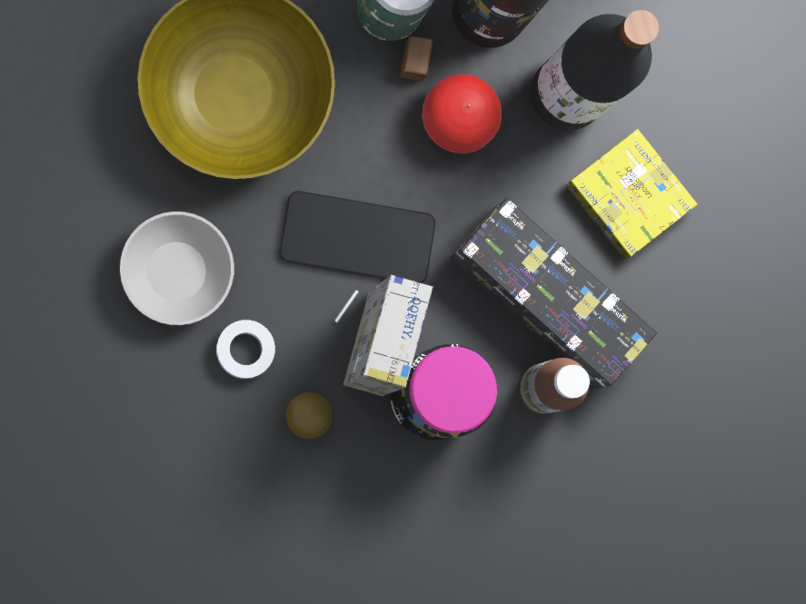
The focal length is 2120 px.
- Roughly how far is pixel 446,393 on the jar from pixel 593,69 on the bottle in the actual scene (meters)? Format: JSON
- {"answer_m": 0.32}
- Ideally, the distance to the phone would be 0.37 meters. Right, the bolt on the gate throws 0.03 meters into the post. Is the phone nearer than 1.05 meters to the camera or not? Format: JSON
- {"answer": false}
